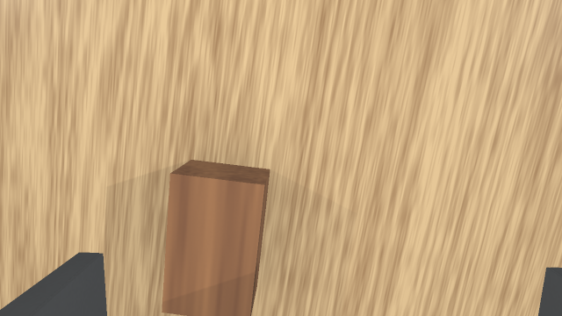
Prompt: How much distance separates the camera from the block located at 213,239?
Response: Approximately 136 mm.

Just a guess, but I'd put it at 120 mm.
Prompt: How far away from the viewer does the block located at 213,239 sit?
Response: The block located at 213,239 sits about 136 mm away.

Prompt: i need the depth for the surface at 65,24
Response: Around 150 mm.

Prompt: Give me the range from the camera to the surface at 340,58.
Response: Close to 148 mm.

